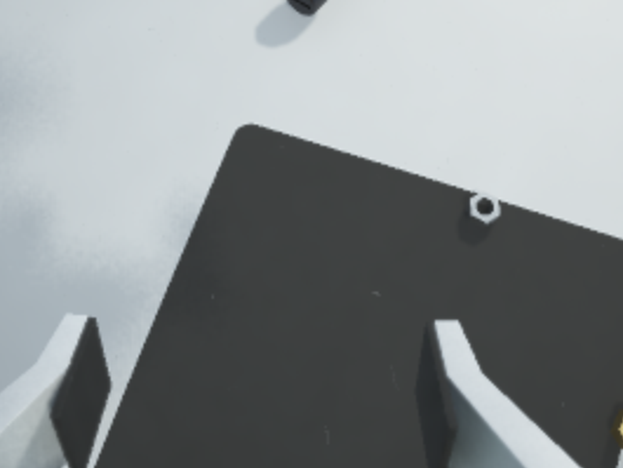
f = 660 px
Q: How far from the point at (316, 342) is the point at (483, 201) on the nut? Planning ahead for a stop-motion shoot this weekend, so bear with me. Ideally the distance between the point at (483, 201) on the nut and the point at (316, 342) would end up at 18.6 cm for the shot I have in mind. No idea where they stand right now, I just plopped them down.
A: 14.3 cm
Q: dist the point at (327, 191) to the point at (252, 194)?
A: 4.9 cm
